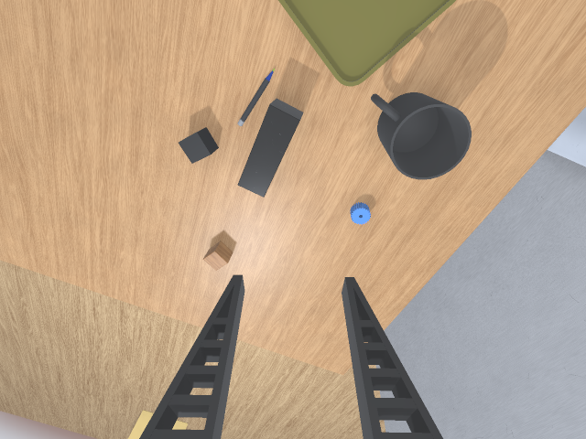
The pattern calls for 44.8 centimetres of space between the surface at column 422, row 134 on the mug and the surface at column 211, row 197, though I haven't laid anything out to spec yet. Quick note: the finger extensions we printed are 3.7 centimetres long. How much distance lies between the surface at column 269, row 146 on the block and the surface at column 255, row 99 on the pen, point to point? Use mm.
82mm.
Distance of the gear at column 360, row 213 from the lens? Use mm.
488mm.
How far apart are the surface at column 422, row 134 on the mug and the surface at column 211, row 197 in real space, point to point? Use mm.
378mm.
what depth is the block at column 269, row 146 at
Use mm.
406mm.
